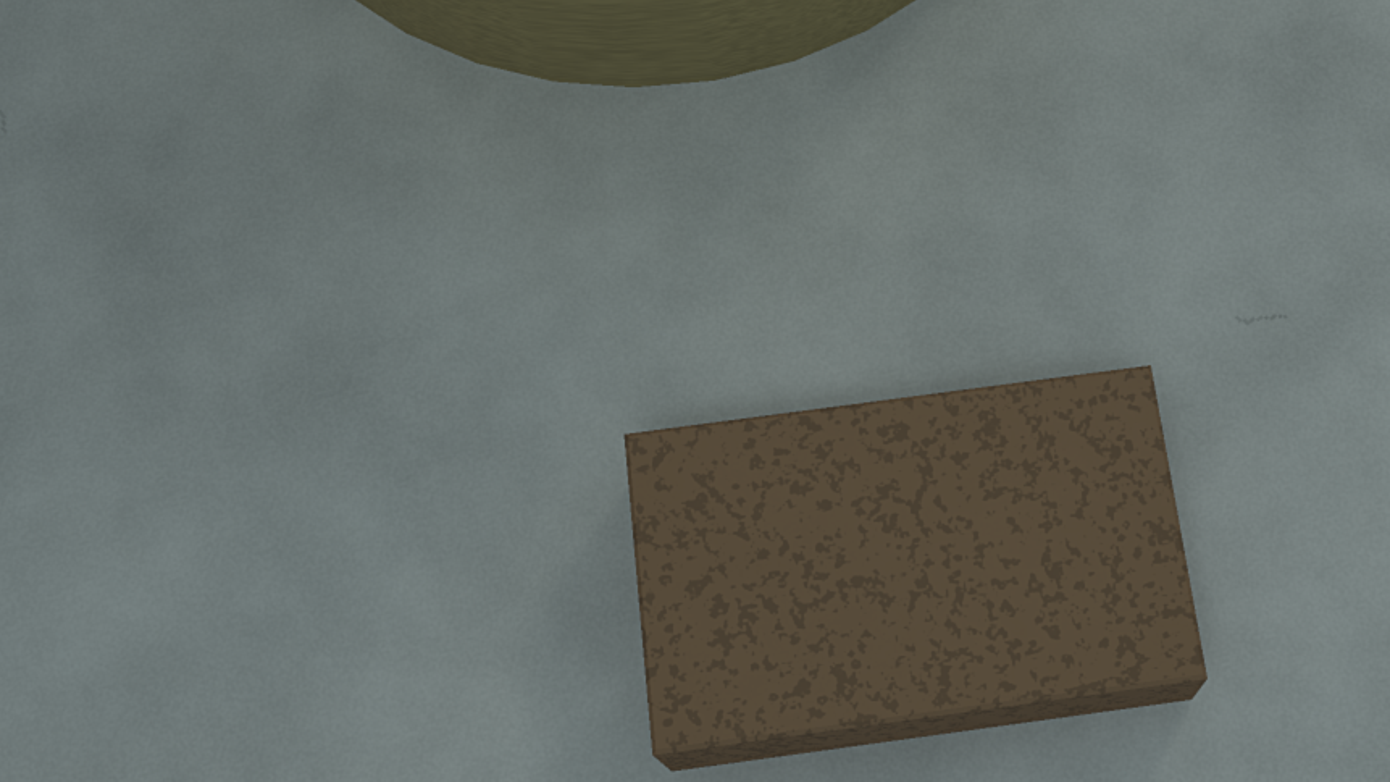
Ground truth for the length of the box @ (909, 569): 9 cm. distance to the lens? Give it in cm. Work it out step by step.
Physical span ≈ 9.0 cm (as stated)
Opposite edges: (639, 604), (1180, 531)
Span in the image = √((1180 − 639)² + (604 − 531)²) = 546 px
Focal length ≈ 1810 px
Distance = focal length × physical span / span in the image = 1810 × 9.0 / 546 = 29.8 cm
